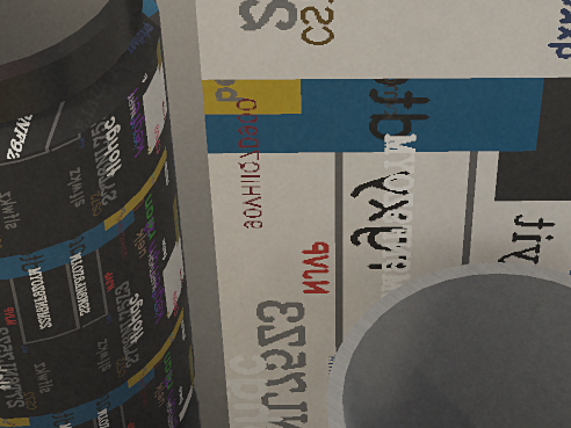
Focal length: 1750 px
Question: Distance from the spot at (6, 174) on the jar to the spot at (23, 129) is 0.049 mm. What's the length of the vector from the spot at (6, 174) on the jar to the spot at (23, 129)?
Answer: 0.049 mm can't be right. It looks like about 10 mm.

